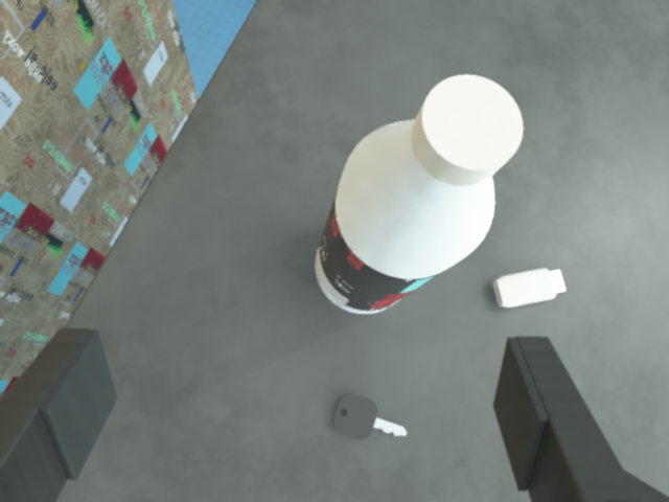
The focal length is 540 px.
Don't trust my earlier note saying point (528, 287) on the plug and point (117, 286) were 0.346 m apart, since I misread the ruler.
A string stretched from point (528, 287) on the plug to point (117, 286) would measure 0.256 m.
